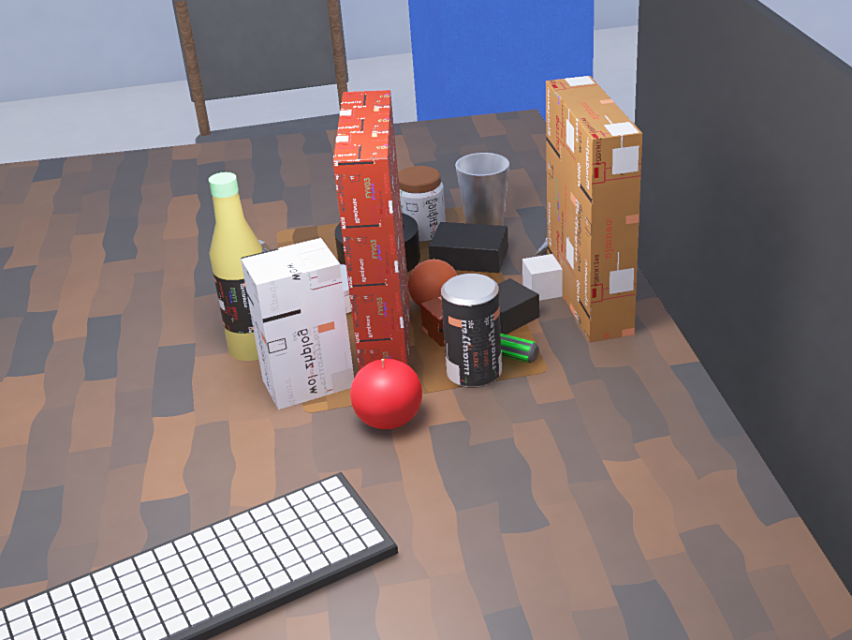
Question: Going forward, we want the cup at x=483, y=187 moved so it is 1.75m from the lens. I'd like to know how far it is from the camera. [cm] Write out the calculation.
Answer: Physical size ≈ 6.5 cm
Endpoints: (460, 187), (506, 190)
Size in pixels = √((506 − 460)² + (190 − 187)²) = 46 px
Focal length ≈ 1100 px
Distance = focal length × physical size ÷ size in pixels = 1100 × 6.5 ÷ 46 = 155.4 cm
